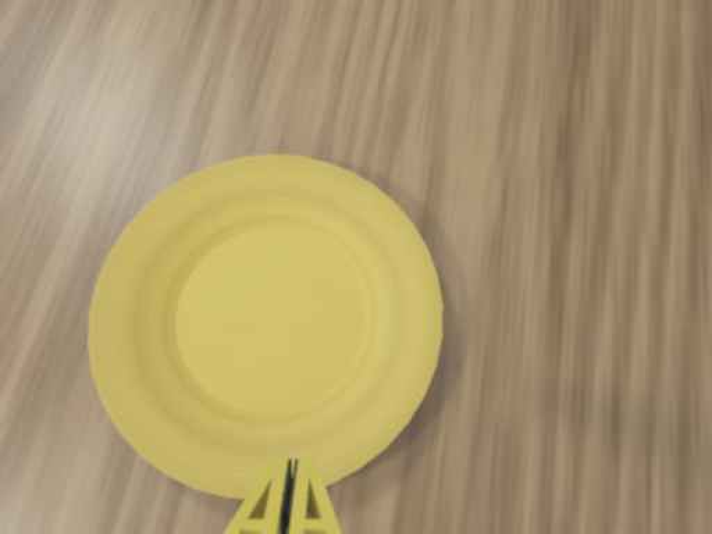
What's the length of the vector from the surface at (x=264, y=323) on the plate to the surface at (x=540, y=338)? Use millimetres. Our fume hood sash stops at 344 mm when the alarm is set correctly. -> Around 128 mm.
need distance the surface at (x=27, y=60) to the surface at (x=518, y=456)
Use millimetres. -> Around 326 mm.
